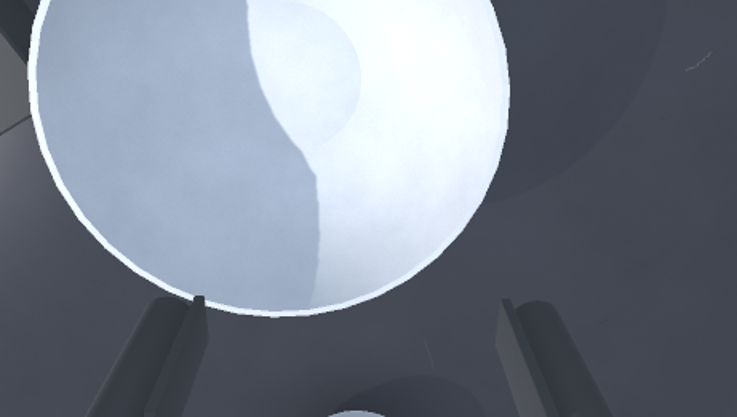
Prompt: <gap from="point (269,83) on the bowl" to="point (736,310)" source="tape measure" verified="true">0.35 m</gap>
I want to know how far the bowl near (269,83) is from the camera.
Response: 0.338 m

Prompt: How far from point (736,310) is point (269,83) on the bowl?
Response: 0.35 m

